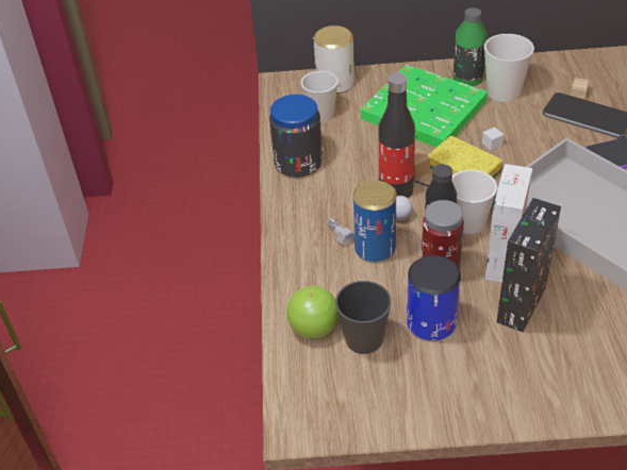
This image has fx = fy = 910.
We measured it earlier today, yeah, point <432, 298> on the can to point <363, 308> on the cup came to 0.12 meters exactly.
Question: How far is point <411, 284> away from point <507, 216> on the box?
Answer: Approximately 0.17 meters.

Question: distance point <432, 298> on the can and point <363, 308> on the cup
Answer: 0.12 meters.

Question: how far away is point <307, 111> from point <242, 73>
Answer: Approximately 1.84 meters.

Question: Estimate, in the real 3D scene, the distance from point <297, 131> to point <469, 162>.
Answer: Approximately 0.3 meters.

